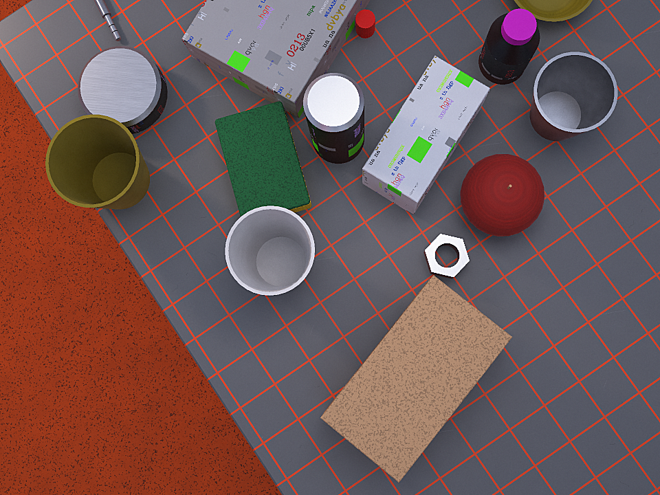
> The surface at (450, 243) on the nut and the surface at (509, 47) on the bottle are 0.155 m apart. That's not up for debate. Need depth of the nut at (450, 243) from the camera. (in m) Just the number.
0.657
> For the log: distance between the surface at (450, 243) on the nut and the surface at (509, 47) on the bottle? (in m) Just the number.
0.155
